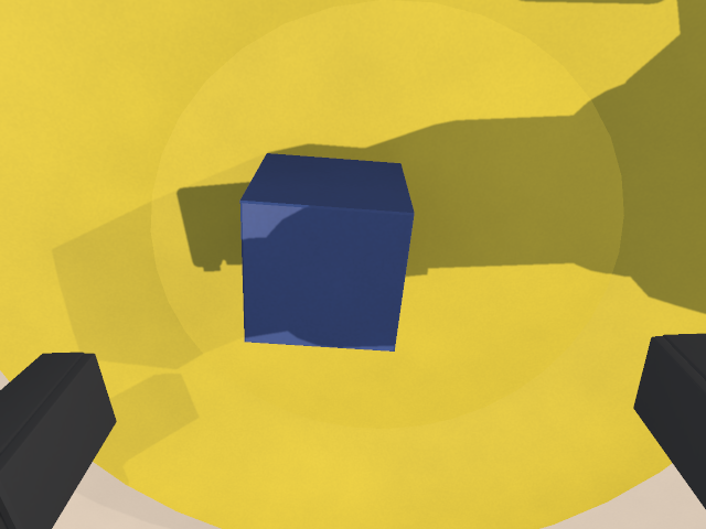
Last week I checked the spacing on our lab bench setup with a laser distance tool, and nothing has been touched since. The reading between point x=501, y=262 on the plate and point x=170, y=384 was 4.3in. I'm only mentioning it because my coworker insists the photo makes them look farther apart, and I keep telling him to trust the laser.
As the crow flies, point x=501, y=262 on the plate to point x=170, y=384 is 4.3in.
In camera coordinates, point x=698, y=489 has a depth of 2.9in.
